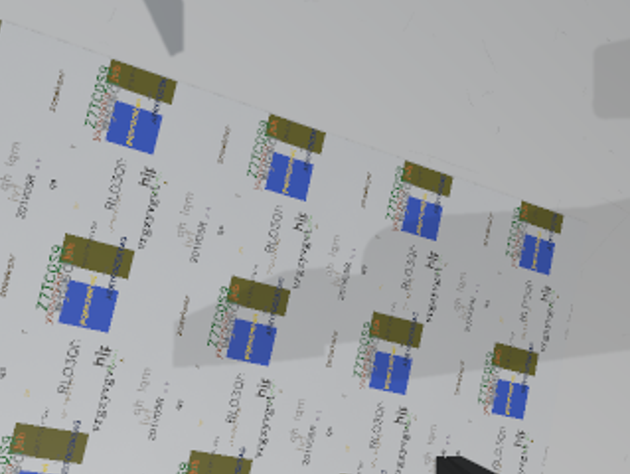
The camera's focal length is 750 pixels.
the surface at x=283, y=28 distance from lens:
26.7 cm
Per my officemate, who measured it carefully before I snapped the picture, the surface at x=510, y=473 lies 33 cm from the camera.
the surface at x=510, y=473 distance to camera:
33 cm
